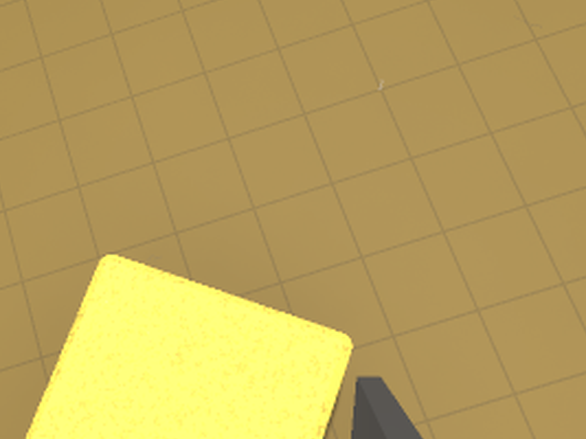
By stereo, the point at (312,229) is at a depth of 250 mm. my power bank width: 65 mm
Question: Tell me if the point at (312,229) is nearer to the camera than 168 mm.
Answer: no

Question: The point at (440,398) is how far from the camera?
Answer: 236 mm

